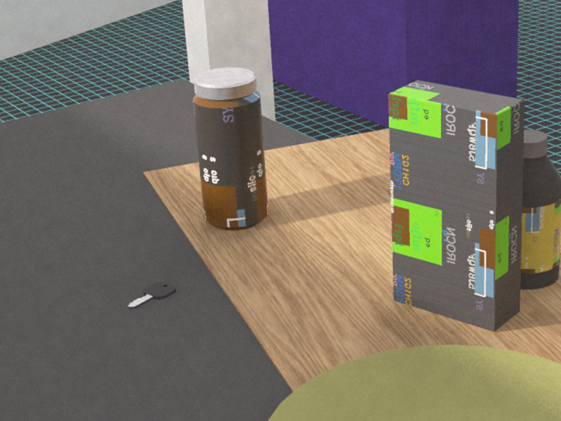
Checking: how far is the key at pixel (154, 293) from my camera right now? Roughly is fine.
41 inches
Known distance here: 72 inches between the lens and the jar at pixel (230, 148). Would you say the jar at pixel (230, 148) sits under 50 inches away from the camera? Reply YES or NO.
NO
